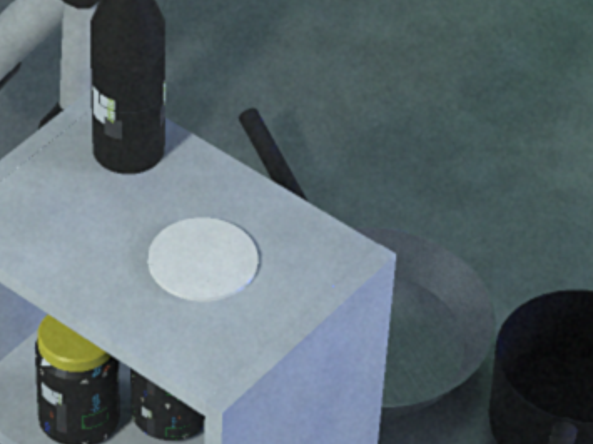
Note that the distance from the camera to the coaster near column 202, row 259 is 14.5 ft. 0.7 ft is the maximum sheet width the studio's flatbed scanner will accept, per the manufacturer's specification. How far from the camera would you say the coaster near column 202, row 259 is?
14.5 ft

